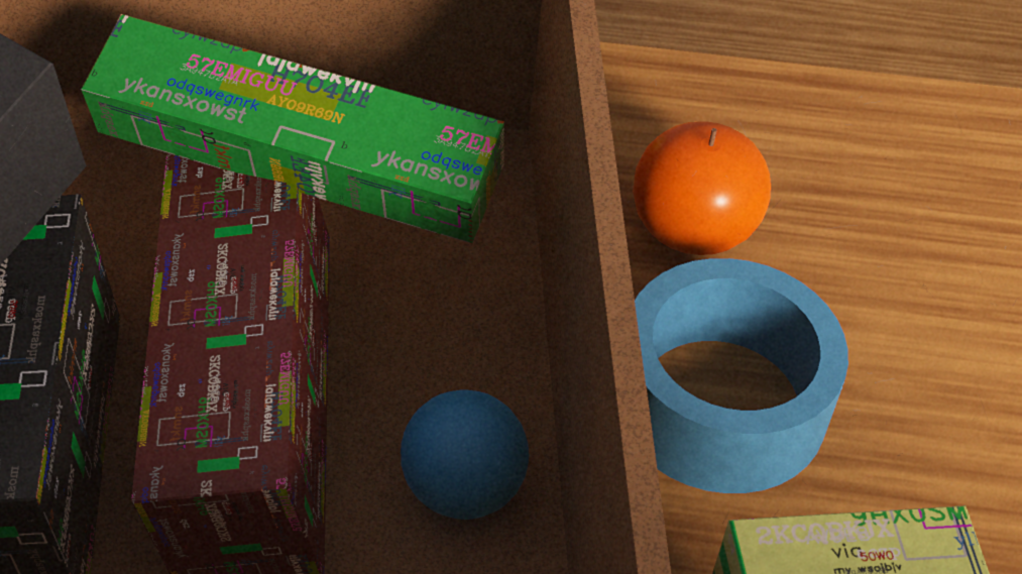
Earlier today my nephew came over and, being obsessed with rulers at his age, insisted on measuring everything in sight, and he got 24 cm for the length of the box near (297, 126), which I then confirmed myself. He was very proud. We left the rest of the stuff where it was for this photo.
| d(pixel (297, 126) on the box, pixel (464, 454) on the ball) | 20.4 cm |
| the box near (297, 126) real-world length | 24 cm |
